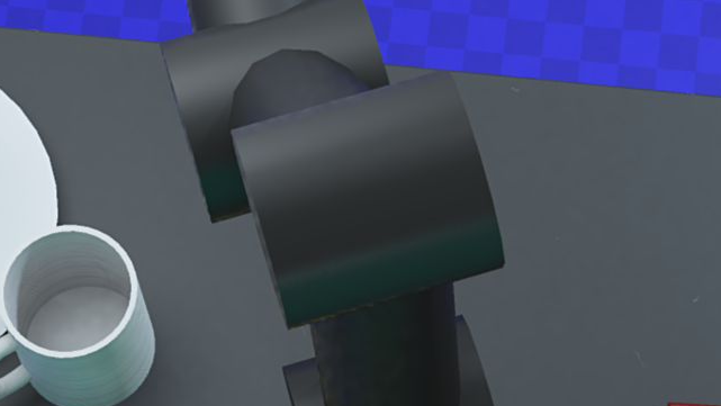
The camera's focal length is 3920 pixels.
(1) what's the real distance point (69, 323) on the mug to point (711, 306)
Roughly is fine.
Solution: About 0.4 m.
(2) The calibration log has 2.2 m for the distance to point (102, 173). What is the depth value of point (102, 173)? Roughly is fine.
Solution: The camera is 2.2 m from point (102, 173).
